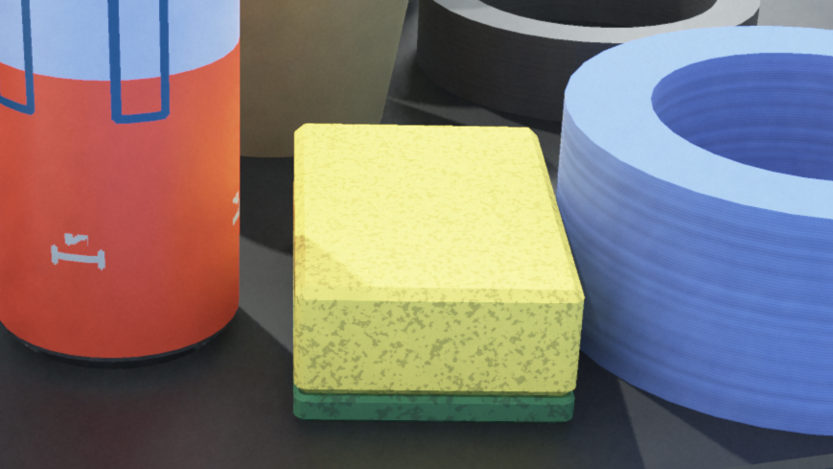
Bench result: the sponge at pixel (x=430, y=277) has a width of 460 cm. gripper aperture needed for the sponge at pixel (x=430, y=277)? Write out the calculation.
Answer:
460 cm can't be right, so I'll go by the picture.
Depth ≈ 38.6 cm
Endpoints: (294, 272), (577, 275)
Span in pixels = √((577 − 294)² + (275 − 272)²) = 283 px
Focal length ≈ 1930 px
Actual span = depth × span in pixels / focal length = 38.6 × 283 / 1930 = 5.7 cm
